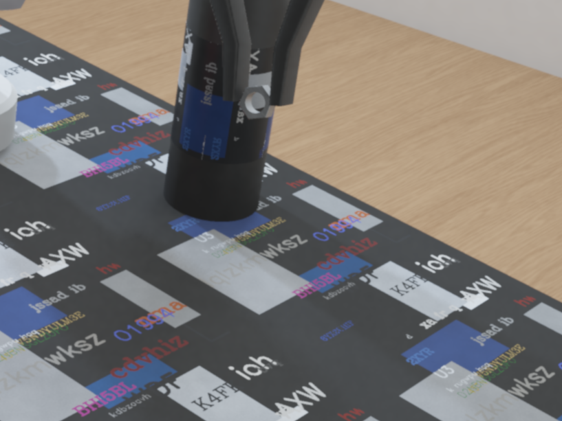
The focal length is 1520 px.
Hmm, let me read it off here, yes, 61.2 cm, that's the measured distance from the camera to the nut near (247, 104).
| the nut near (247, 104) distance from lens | 61.2 cm |
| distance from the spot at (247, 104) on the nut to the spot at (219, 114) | 27.7 cm |
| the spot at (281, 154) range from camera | 309.7 cm |
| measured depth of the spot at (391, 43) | 372.2 cm |
